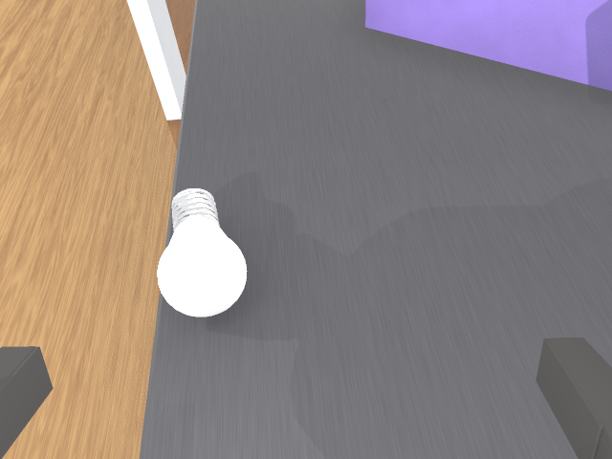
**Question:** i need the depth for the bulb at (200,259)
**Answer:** The camera is 161 millimetres from the bulb at (200,259).

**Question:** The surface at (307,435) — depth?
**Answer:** The surface at (307,435) sits about 150 millimetres away.

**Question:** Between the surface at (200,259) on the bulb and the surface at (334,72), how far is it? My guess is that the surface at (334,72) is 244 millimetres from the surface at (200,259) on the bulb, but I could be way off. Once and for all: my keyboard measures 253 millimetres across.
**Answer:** It comes to 166 millimetres.

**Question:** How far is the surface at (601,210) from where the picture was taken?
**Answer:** I'd estimate 201 millimetres.

